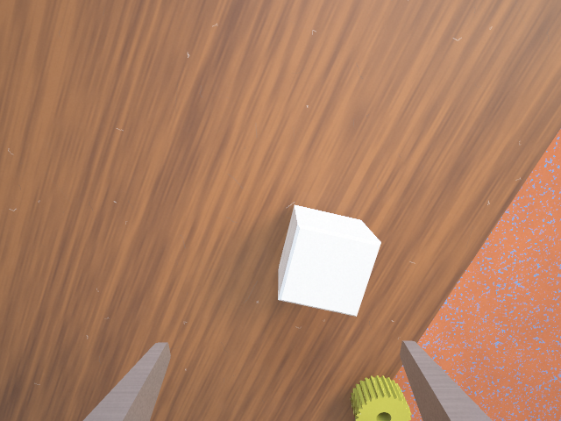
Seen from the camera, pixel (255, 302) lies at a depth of 162mm.
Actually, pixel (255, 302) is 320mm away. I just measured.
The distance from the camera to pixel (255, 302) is 320mm.
